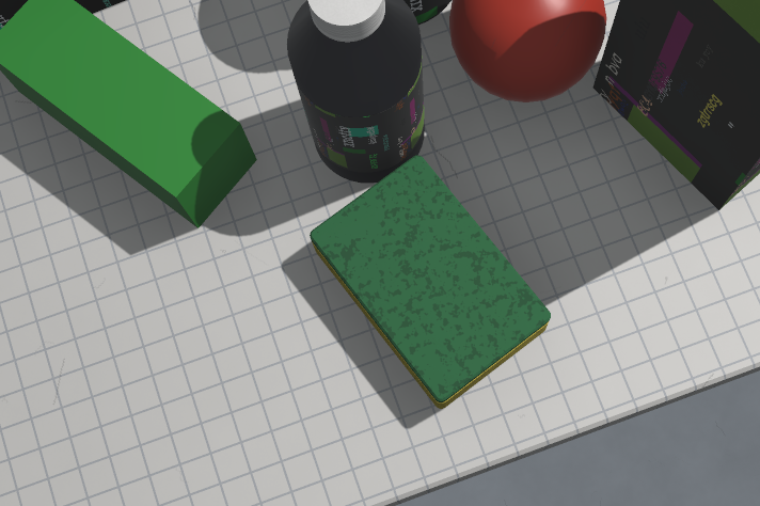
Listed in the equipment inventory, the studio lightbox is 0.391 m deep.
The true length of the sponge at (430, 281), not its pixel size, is 0.104 m.
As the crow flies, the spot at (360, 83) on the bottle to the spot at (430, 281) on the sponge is 0.103 m.
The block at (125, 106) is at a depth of 0.499 m.
